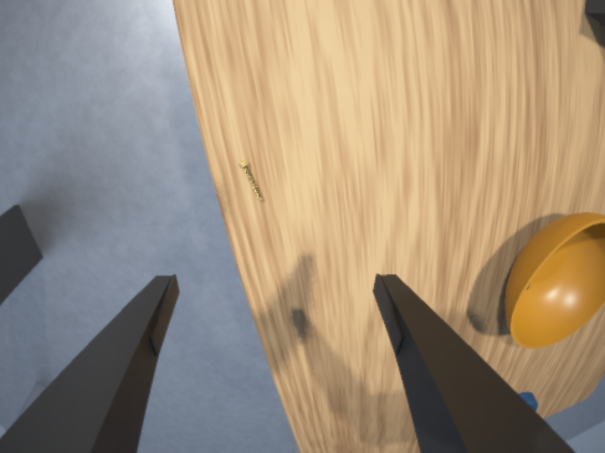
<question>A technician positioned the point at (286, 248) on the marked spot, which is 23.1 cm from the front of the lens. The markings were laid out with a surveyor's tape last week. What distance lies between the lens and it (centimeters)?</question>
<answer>23.1 cm.</answer>
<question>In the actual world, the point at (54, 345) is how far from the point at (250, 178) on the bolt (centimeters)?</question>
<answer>~228.4 cm.</answer>
